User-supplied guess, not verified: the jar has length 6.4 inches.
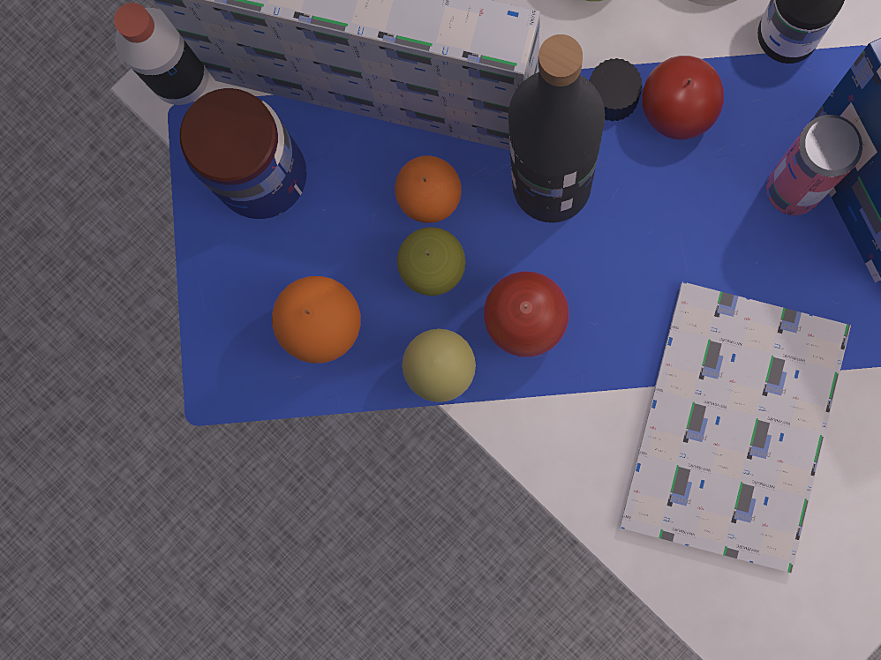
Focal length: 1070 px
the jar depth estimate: 35.6 inches
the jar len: 5.1 inches
